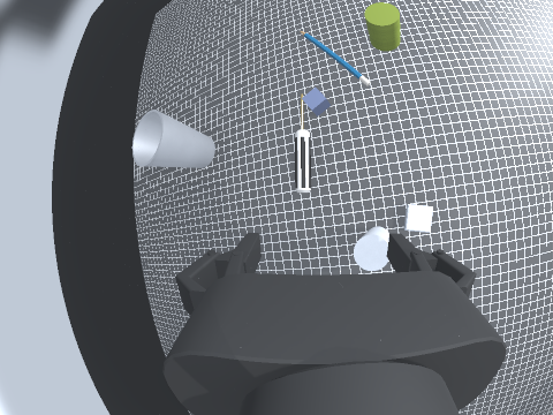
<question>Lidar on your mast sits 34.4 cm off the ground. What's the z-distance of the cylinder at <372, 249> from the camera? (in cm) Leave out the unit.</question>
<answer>18.6</answer>
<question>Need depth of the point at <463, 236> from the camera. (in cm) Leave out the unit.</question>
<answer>21.8</answer>
